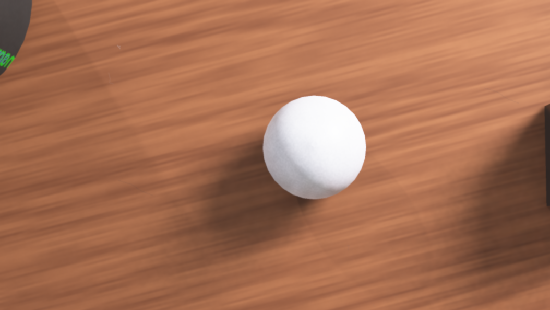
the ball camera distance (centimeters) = 33.4
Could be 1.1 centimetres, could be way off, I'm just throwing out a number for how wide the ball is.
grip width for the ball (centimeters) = 3.8
